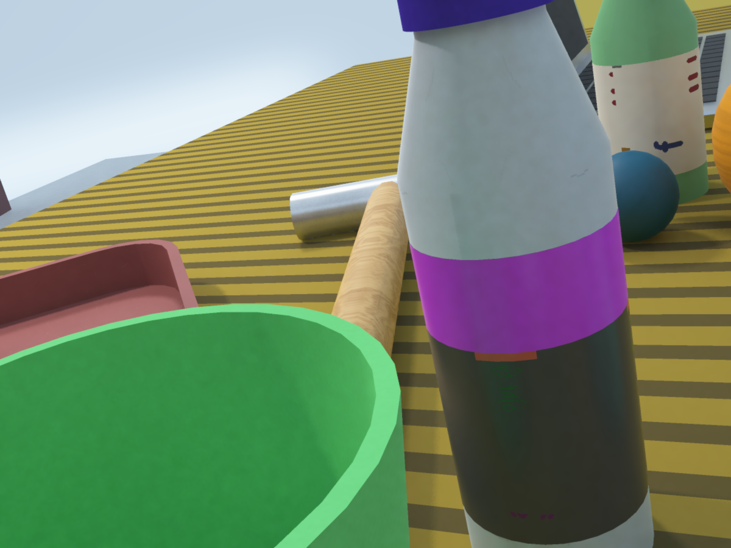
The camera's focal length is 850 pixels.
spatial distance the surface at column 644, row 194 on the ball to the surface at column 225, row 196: 13.8 inches
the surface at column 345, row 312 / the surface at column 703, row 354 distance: 4.7 inches
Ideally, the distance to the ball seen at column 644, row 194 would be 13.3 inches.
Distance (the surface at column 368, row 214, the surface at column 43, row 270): 6.8 inches
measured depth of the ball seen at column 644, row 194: 13.8 inches
